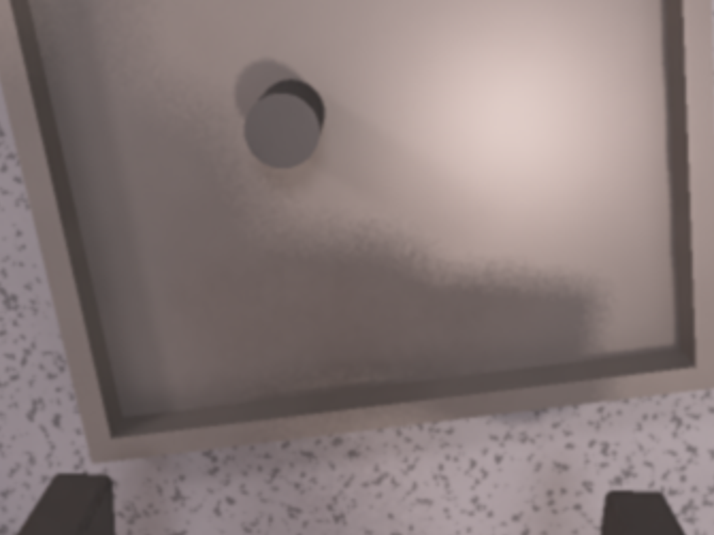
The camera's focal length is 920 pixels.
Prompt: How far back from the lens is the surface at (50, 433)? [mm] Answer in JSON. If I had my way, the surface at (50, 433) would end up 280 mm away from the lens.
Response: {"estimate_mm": 228}

